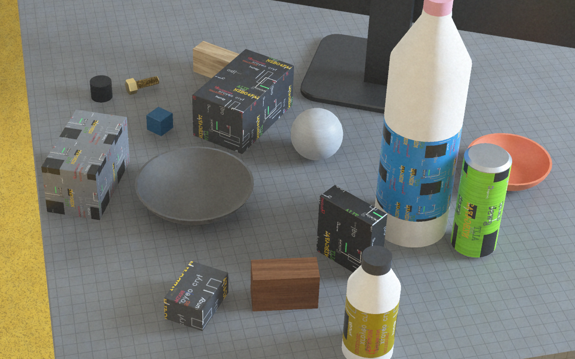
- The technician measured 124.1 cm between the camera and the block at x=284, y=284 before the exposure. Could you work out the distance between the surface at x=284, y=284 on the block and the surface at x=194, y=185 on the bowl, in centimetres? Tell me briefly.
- Straight line: 23.8 cm.
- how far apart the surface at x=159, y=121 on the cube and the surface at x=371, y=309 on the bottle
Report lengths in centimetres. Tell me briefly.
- 46.9 cm
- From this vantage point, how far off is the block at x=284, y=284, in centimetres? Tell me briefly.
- 124.1 cm.
